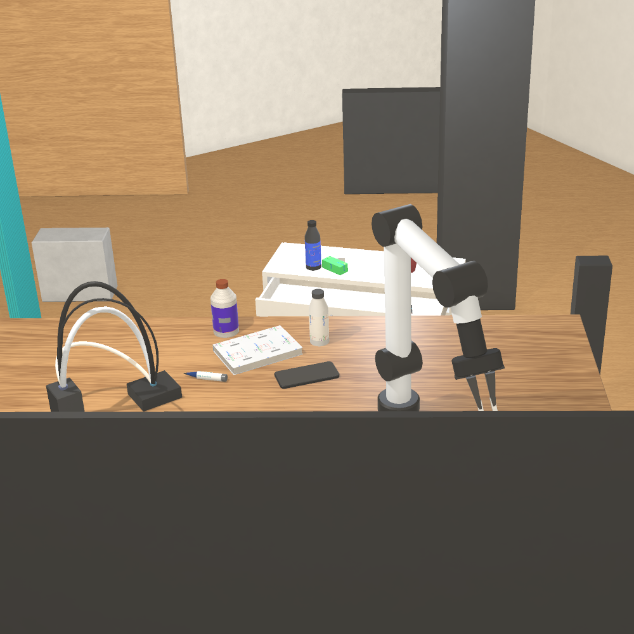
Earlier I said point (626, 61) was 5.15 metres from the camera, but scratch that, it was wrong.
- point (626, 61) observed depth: 5.33 metres
